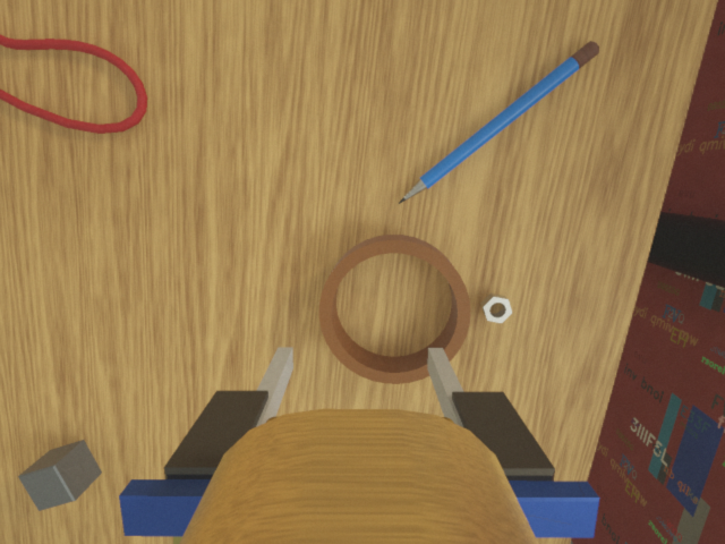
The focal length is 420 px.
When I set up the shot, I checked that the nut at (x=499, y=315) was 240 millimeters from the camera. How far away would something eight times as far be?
1920 millimeters
